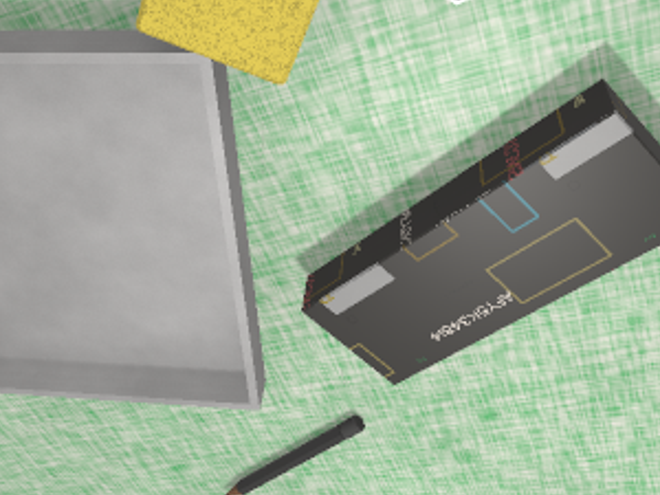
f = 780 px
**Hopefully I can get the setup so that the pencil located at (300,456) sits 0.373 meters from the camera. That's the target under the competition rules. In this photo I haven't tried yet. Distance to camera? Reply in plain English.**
Roughly 0.461 meters from the viewpoint.

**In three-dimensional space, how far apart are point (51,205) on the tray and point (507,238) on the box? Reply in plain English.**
They're about 0.208 meters apart.

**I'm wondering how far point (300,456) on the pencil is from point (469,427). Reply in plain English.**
It's about 0.098 meters.

